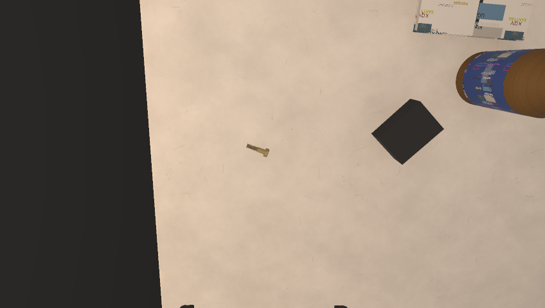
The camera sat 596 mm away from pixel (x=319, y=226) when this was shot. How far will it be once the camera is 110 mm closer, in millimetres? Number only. 486
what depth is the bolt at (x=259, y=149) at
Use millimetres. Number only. 552
